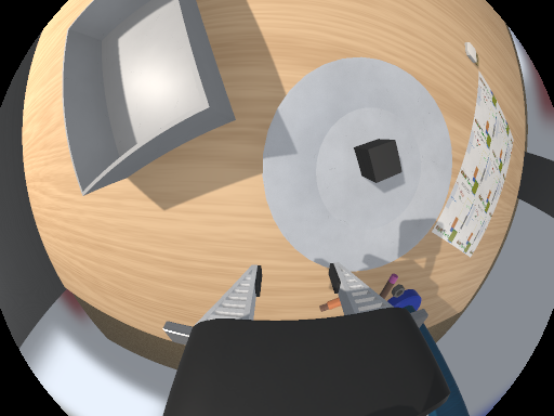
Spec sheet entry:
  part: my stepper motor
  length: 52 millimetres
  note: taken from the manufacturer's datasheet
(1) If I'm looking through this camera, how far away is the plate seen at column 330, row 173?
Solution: Approx. 163 millimetres
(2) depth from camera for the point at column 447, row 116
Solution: Approx. 137 millimetres
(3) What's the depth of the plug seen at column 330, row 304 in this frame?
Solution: Approx. 220 millimetres
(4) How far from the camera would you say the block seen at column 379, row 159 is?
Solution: Approx. 129 millimetres
